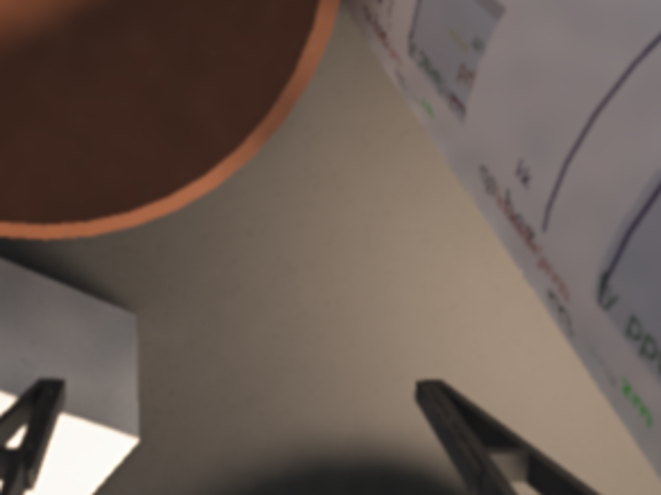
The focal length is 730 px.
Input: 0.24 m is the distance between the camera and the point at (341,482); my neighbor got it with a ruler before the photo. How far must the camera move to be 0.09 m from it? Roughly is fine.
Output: 0.15 m.
